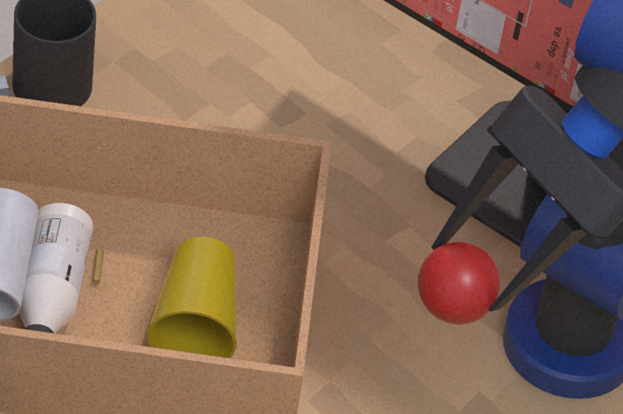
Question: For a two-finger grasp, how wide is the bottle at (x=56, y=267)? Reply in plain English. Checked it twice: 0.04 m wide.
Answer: The true width of the bottle at (x=56, y=267) is 0.04 m.

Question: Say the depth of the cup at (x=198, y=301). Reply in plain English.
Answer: The distance from the camera to the cup at (x=198, y=301) is 1.71 m.

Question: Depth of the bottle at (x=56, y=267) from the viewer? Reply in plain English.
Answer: The camera is separated from the bottle at (x=56, y=267) by 1.75 m.

